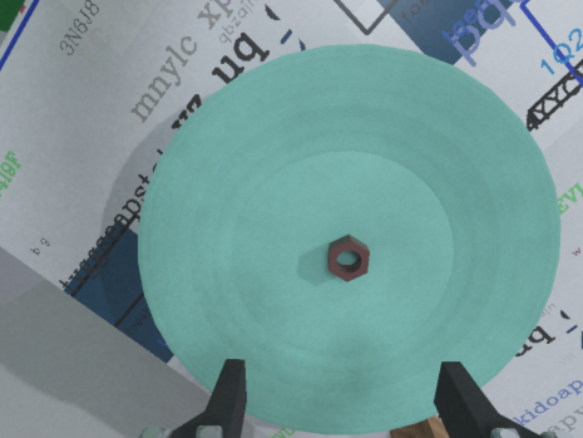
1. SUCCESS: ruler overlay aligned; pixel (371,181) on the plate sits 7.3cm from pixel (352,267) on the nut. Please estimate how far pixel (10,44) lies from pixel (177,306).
23.3cm.
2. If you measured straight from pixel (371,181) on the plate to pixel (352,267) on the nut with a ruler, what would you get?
7.3cm.
